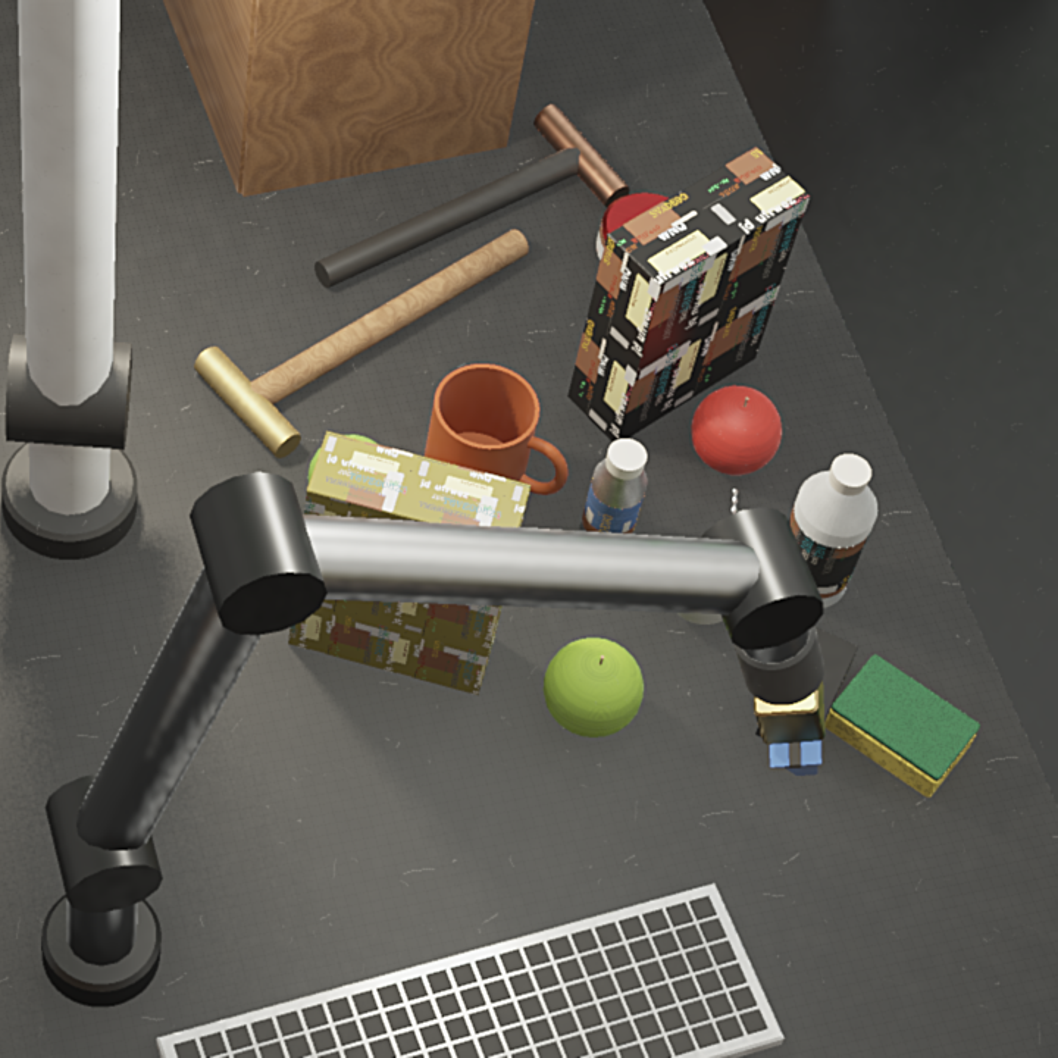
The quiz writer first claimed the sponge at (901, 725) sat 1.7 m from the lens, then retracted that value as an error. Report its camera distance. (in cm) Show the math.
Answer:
Physical span ≈ 9.9 cm
Opposite edges: (847, 688), (955, 762)
Span in the image = √((955 − 847)² + (762 − 688)²) = 131 px
Focal length ≈ 2770 px
Distance from the camera = focal length × physical span / span in the image = 2770 × 9.9 / 131 = 209.3 cm
